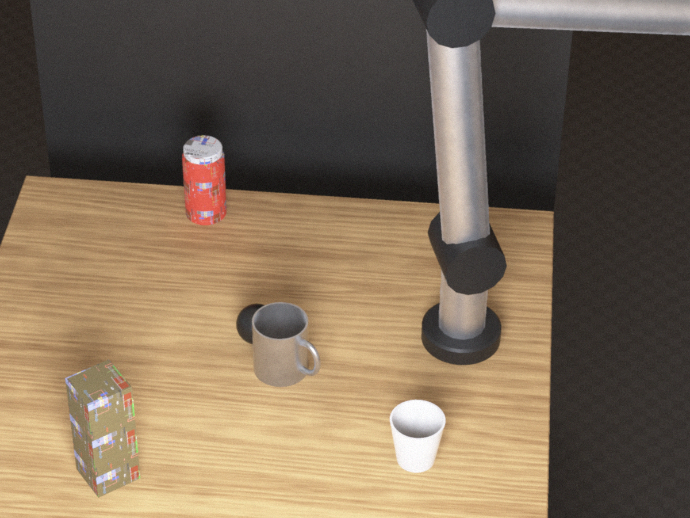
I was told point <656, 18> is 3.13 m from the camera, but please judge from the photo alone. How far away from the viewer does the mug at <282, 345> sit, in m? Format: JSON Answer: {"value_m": 2.89}
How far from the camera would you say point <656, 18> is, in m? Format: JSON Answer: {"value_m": 2.65}
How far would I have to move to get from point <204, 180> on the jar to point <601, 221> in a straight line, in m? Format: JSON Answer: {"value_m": 1.38}
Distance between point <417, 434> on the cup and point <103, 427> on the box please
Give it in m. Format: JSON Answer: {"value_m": 0.48}
